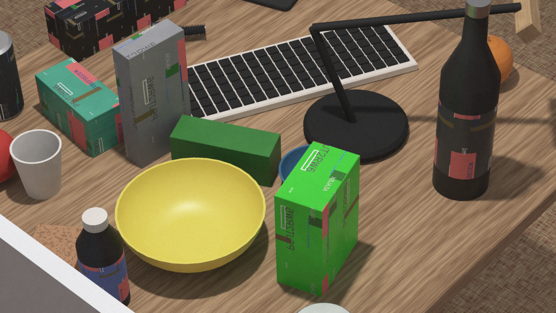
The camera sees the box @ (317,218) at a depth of 154cm.
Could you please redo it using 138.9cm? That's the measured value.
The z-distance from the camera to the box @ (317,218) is 138.9cm.
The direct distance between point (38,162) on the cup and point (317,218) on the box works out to 36.4cm.
